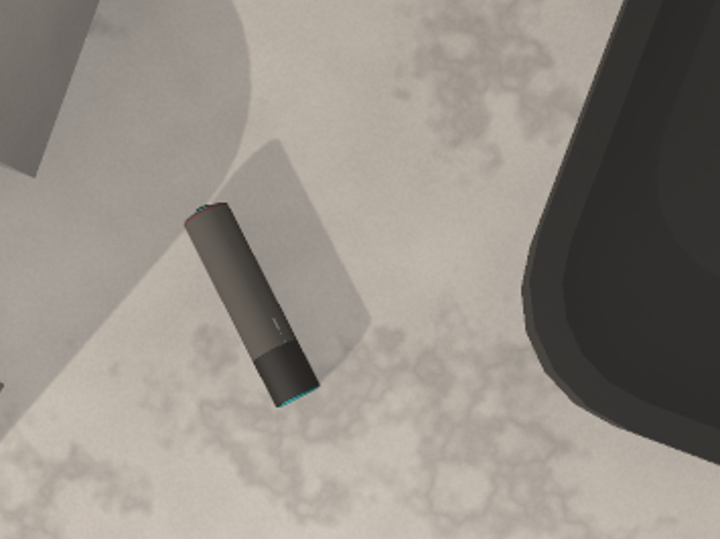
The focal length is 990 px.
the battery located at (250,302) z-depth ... 20.4 cm
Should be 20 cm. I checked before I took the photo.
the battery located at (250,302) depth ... 20 cm
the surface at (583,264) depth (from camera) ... 20.3 cm
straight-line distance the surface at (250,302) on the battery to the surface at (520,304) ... 5.5 cm
